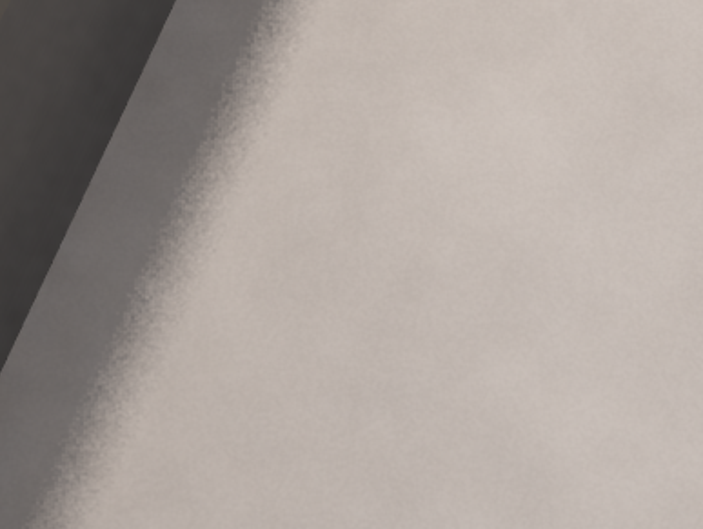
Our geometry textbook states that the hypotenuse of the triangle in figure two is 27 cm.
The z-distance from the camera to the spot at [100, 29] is 31.3 cm.
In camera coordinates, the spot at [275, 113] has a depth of 34.4 cm.
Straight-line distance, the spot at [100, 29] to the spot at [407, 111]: 5.9 cm.
